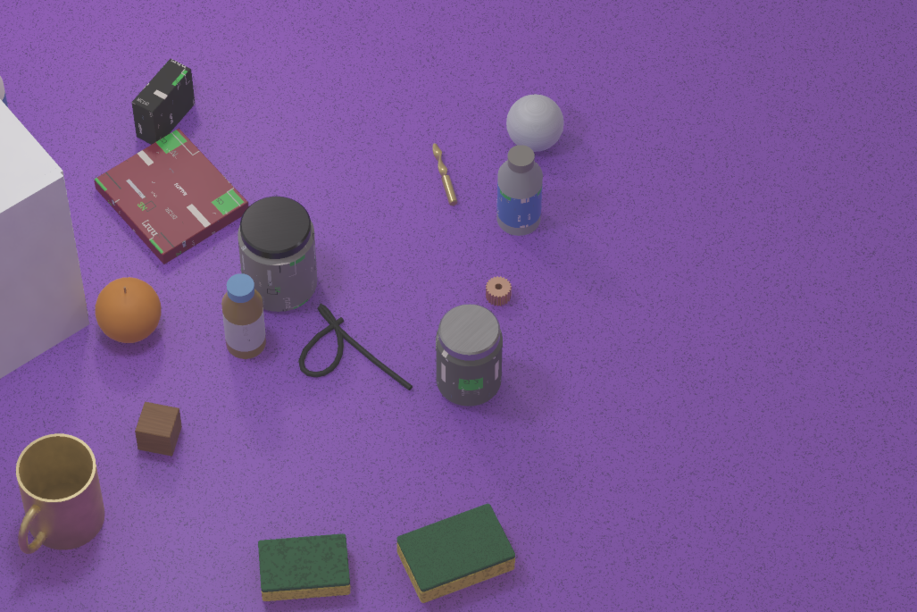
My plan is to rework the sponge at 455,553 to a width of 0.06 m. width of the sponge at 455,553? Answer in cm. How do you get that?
Distance from the camera ≈ 300.6 cm
Edge pixels: (443, 519), (468, 586)
Apparent span = √((468 - 443)² + (586 - 519)²) = 72 px
Focal length ≈ 2860 px
Actual span = distance from the camera × apparent span / focal length = 300.6 × 72 / 2860 = 7.6 cm
